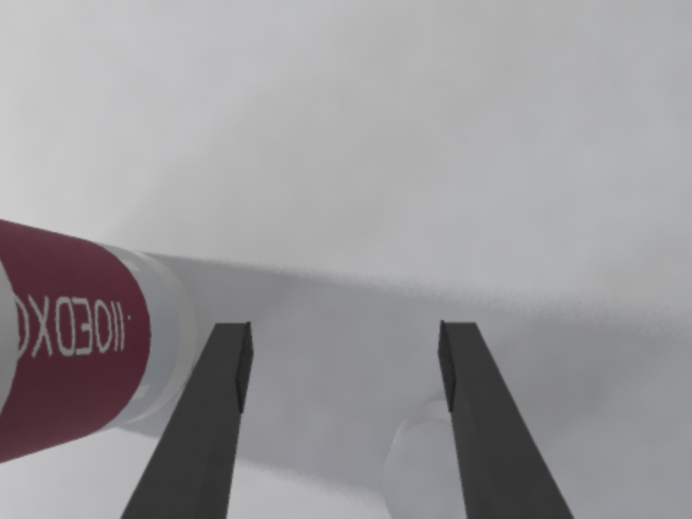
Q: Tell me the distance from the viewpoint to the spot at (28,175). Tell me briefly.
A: 9.3 inches from the camera.
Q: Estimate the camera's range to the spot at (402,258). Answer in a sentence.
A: I'd estimate 8.4 inches.
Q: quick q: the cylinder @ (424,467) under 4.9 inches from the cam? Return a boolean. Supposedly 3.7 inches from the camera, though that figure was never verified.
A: false
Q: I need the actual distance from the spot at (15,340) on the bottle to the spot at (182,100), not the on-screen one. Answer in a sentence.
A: It comes to 5 inches.
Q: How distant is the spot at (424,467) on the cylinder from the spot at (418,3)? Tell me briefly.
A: Roughly 5.9 inches in a straight line.
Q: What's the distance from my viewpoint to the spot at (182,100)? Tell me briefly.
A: 9 inches from the camera.
